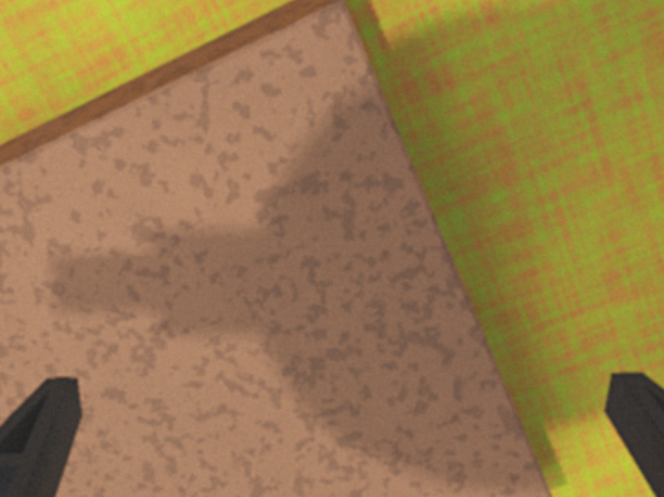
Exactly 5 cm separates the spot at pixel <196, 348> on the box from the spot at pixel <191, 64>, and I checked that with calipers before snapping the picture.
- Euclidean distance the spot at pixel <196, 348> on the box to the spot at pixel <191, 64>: 5 cm
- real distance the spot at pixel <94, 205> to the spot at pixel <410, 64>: 6 cm
